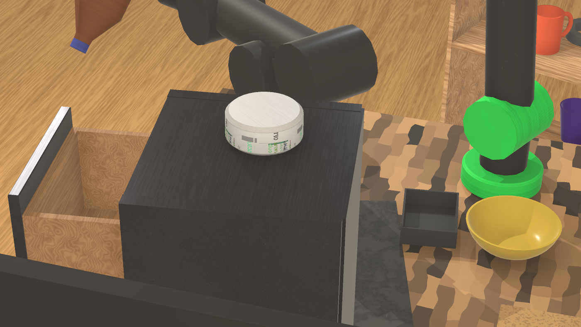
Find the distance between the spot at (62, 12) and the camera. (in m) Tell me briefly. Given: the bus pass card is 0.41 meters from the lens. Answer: In camera coordinates, the spot at (62, 12) has a depth of 4.03 meters.
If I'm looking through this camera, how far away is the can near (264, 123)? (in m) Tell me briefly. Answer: The can near (264, 123) has a depth from the camera of 1.27 meters.
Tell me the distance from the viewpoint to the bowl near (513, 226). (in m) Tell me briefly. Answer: The range from the camera to the bowl near (513, 226) is 1.74 meters.
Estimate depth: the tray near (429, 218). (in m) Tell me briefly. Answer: The distance from the camera to the tray near (429, 218) is 1.76 meters.
